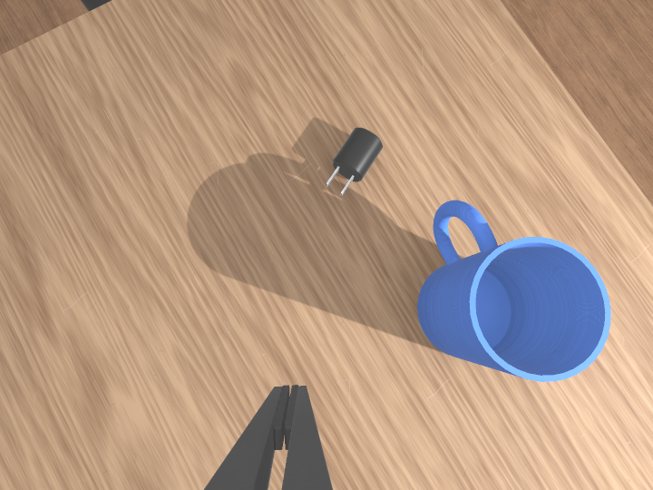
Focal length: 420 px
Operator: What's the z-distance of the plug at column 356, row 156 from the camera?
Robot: The plug at column 356, row 156 sits 302 mm from the camera.
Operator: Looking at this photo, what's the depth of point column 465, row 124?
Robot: The camera depth at point column 465, row 124 is 337 mm.
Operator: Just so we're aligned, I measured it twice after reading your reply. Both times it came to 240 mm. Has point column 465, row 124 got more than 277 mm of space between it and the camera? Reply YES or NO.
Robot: NO
